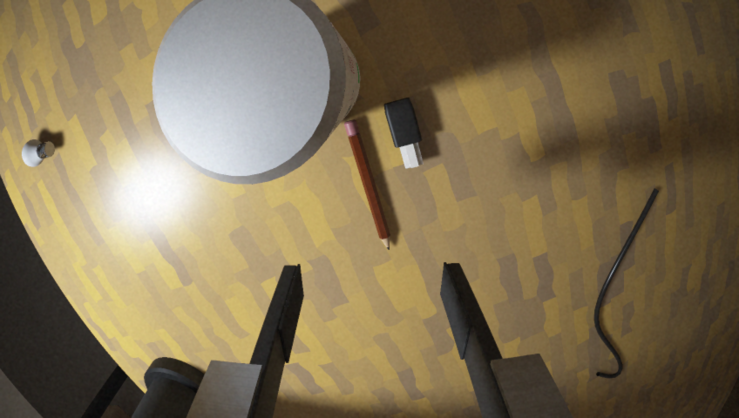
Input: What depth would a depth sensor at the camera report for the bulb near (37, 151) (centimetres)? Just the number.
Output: 20
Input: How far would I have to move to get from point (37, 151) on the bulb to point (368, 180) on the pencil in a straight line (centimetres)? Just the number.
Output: 29.3
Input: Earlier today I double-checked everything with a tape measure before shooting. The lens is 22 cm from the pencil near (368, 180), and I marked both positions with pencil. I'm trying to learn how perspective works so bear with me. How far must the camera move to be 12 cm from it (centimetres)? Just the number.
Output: 10
